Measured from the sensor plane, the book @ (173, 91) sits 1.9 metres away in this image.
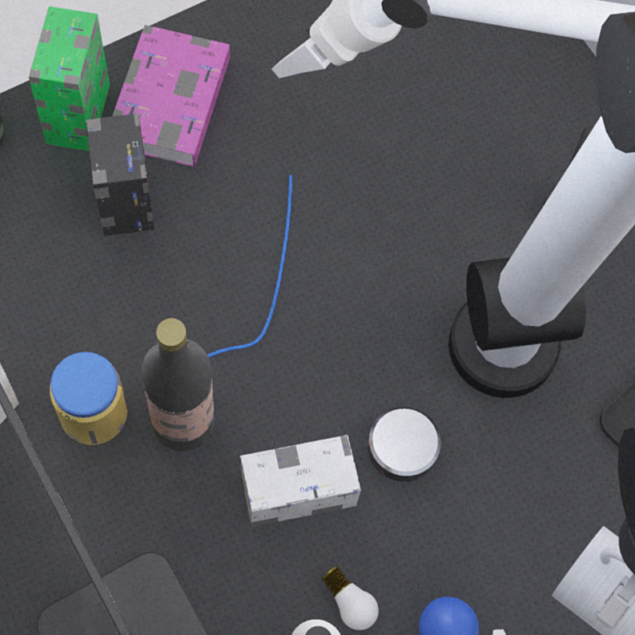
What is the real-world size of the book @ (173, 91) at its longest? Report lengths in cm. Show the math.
Distance from the camera ≈ 190.0 cm (from the question)
Endpoints: (149, 155), (188, 34)
Span in the image = √((188 - 149)² + (155 - 34)²) = 127 px
Focal length ≈ 1400 px
Actual span = distance from the camera · span in the image / focal length = 190.0 · 127 / 1400 = 17.2 cm
